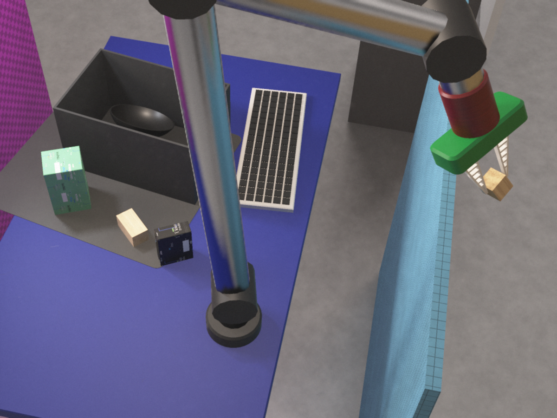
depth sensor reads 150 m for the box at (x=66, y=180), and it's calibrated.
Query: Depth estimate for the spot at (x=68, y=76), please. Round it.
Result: Around 304 cm
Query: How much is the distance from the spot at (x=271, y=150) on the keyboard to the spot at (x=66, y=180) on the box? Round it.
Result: Around 45 cm
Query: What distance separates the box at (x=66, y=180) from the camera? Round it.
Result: Roughly 152 cm. The 150 m figure must have the wrong number or unit.
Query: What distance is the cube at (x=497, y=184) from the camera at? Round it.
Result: Around 116 cm
